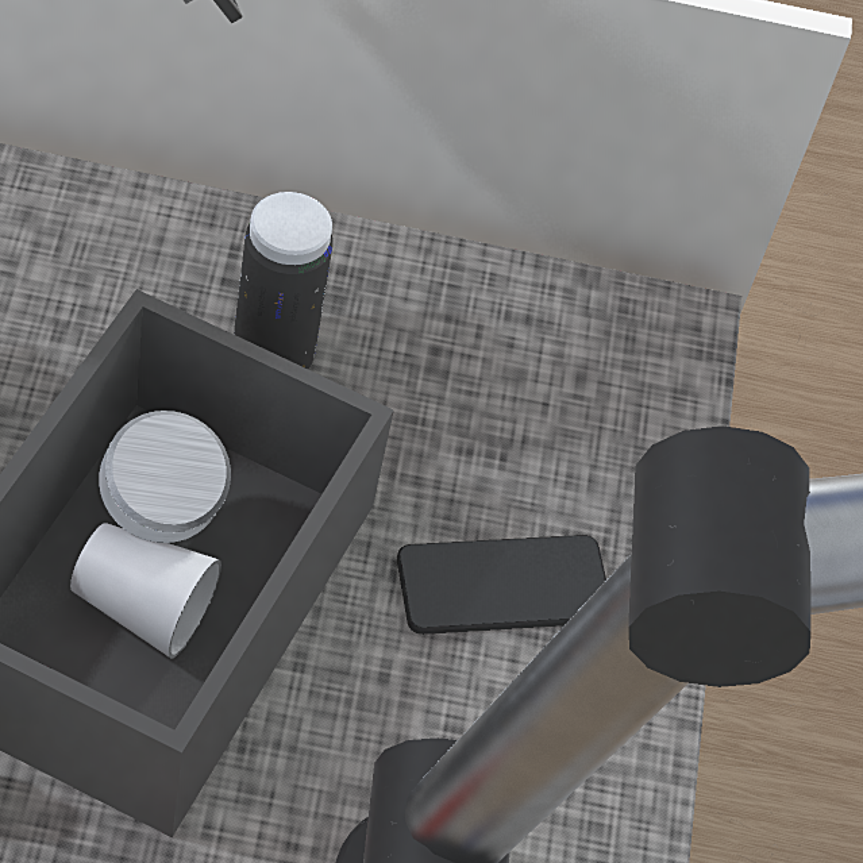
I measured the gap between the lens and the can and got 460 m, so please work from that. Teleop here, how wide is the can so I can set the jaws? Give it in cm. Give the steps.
460 m can't be right, so I'll go by the picture.
Depth ≈ 157.8 cm
Edge pixels: (111, 444), (217, 508)
Span in pixels = √((217 − 111)² + (508 − 444)²) = 124 px
Focal length ≈ 2370 px
Real span = depth × span in pixels ÷ focal length = 157.8 × 124 ÷ 2370 = 8.3 cm
